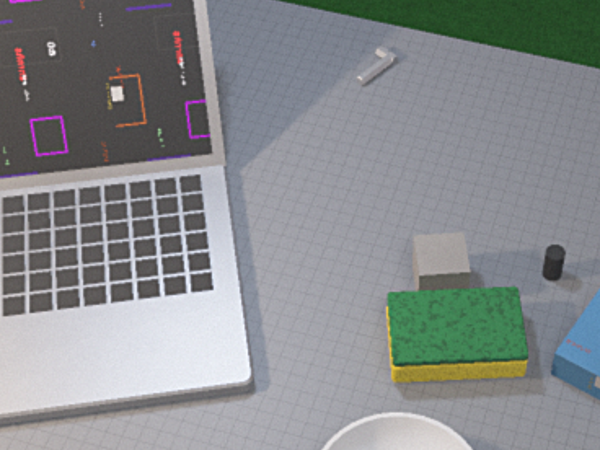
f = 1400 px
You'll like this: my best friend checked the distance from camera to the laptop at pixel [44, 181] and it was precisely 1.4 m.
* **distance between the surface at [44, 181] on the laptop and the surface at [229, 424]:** 0.332 m.
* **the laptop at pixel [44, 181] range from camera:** 1.4 m.
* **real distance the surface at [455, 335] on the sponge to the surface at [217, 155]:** 0.321 m.
